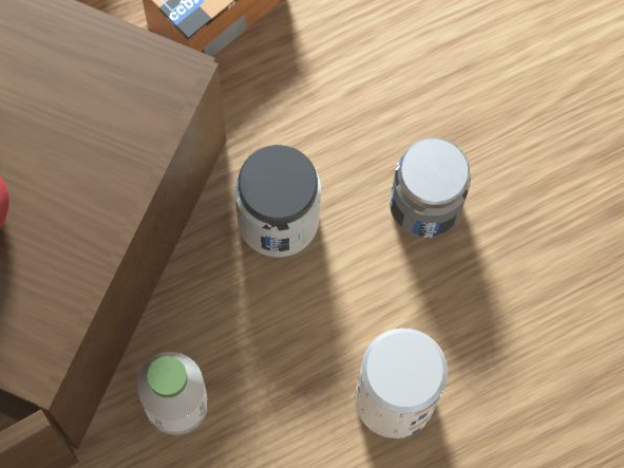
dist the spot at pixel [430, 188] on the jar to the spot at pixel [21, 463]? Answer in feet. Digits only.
1.3
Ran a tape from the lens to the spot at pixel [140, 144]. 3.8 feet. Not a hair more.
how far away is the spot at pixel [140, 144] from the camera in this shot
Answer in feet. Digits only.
3.8
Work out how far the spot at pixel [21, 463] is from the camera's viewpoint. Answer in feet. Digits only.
3.8
